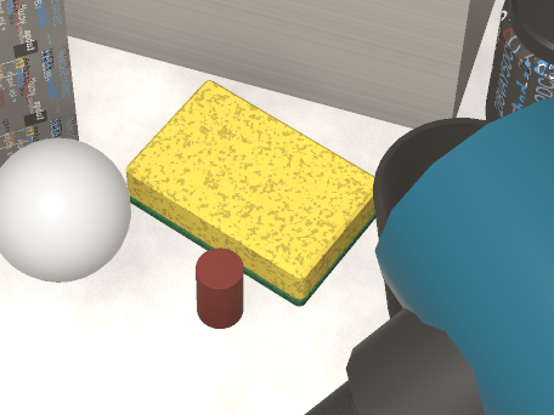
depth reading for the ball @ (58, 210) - 95.6 cm
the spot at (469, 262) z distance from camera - 62 cm
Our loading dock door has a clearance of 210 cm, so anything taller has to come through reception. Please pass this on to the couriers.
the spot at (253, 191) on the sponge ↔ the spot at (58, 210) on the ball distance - 10.4 cm
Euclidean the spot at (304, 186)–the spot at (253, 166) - 2.8 cm
